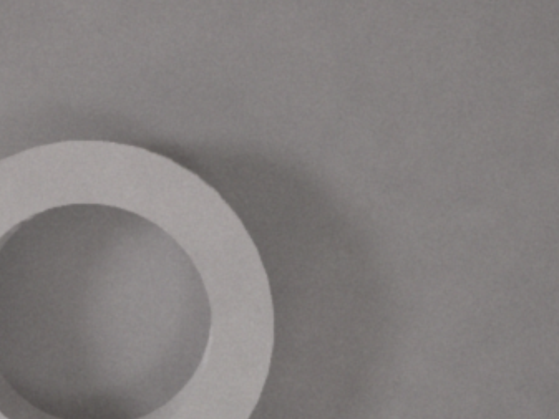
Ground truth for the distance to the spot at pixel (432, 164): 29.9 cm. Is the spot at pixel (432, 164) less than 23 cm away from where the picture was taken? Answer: no
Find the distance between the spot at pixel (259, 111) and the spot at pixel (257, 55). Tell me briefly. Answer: Straight line: 1.8 cm.
